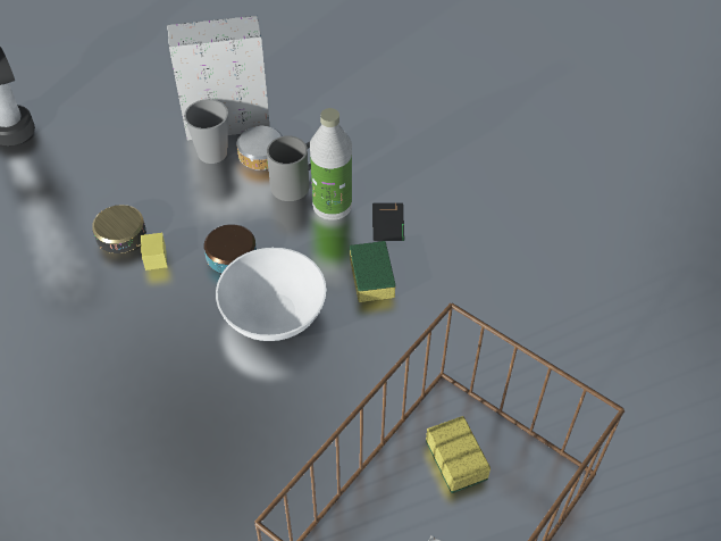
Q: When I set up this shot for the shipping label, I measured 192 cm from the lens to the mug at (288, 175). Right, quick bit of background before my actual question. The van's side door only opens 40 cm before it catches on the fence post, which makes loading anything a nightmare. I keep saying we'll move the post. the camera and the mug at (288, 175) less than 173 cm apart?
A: No.
